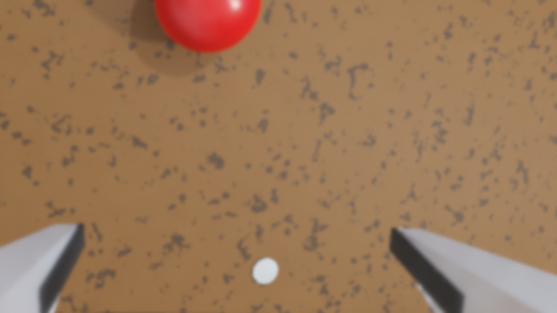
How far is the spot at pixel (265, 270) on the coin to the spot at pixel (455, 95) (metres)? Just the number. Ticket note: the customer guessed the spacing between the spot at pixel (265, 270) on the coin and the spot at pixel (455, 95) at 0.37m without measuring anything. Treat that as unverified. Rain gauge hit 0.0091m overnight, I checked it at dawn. 0.22
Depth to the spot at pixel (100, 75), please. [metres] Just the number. 0.26
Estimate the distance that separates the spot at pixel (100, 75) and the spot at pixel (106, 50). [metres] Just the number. 0.02
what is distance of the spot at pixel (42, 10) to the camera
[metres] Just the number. 0.24
